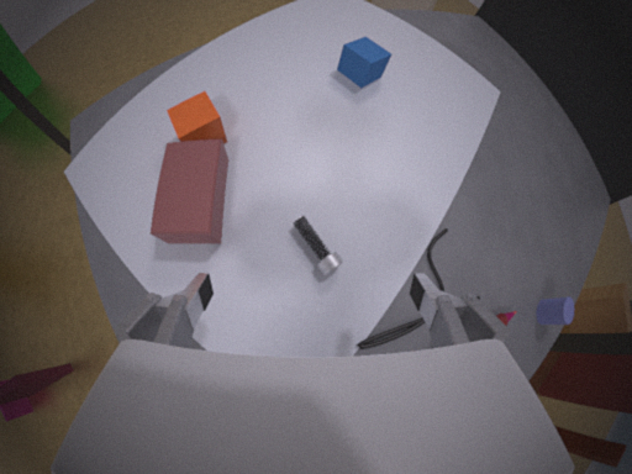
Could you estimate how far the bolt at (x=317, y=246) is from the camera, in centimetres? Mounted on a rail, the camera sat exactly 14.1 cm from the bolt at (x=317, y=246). The depth of the bolt at (x=317, y=246) is 14.1 cm.
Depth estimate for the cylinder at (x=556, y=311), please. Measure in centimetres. The cylinder at (x=556, y=311) has a depth from the camera of 14.1 cm.
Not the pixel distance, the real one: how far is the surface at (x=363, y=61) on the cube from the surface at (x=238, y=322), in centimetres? As the crow flies, the surface at (x=363, y=61) on the cube to the surface at (x=238, y=322) is 19.8 cm.
